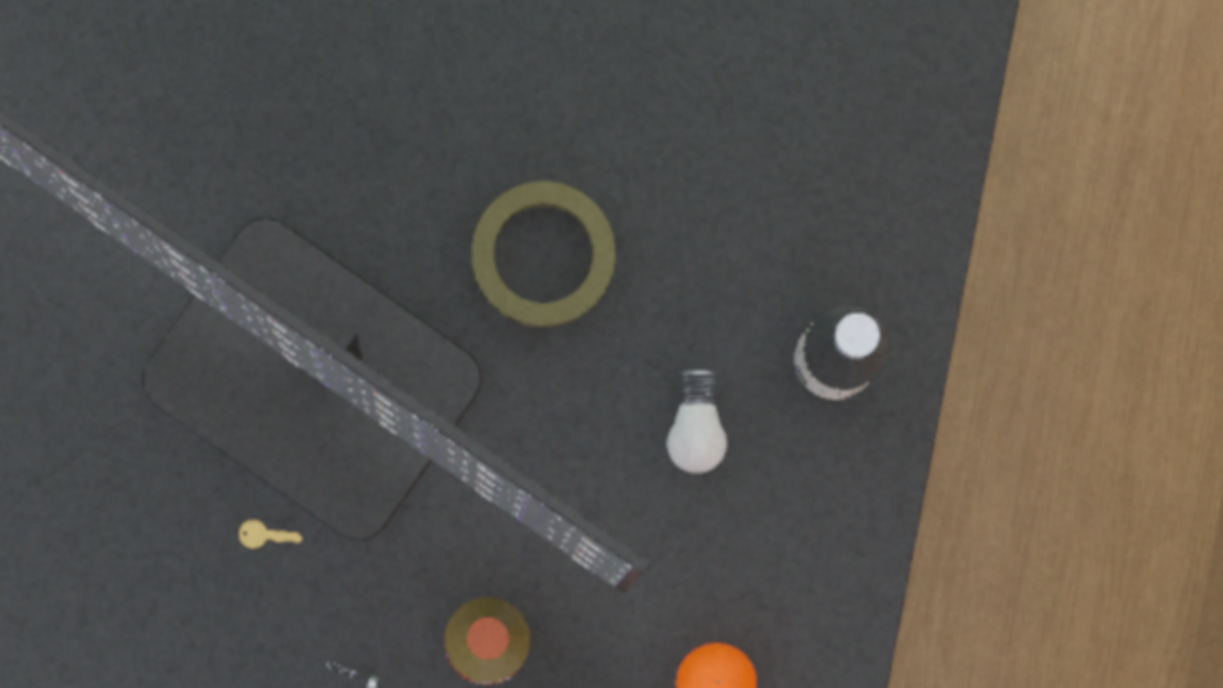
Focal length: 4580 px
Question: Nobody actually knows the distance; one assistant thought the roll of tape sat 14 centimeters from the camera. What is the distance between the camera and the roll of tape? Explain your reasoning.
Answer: Physical size ~ 10.7 cm
Edges: (472, 254), (614, 254)
Size in pixels = 614 - 472 = 142 px
Distance = focal length * physical size / size in pixels = 4580 * 10.7 / 142 = 345.1 cm
